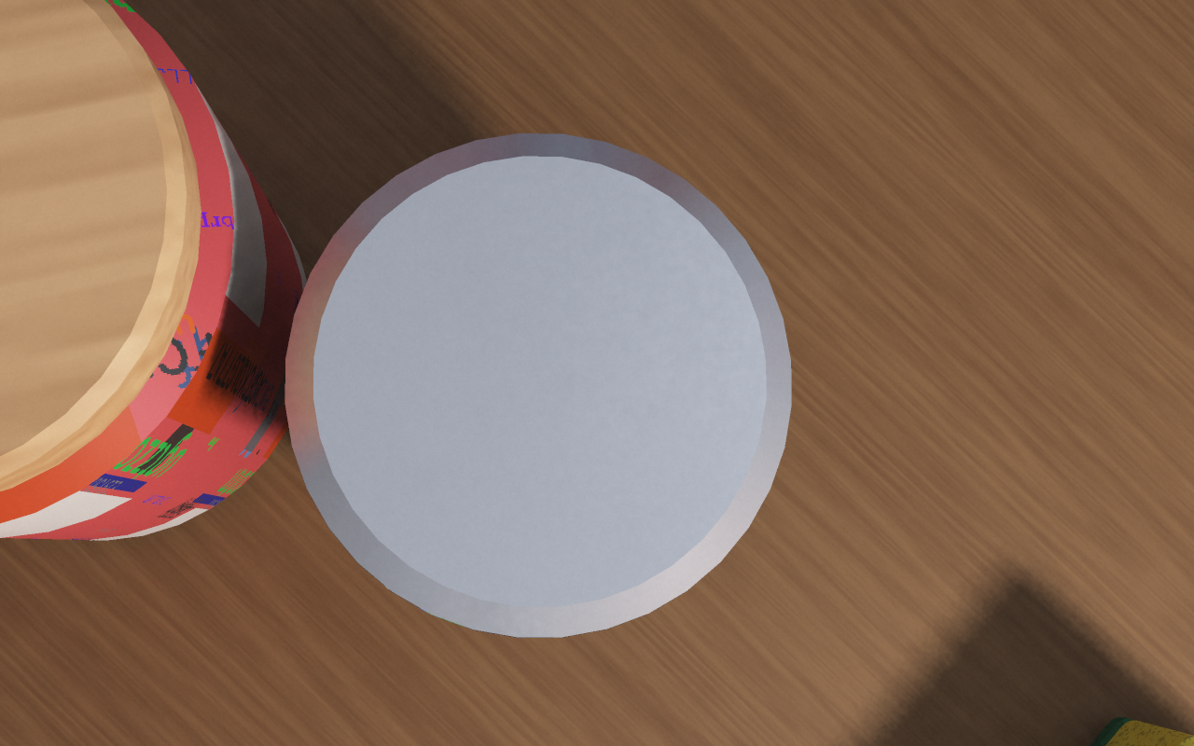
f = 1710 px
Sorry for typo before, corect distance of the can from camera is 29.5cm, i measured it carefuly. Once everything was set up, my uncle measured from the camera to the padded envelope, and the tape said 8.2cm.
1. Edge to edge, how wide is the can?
8.8cm
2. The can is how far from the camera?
29.5cm
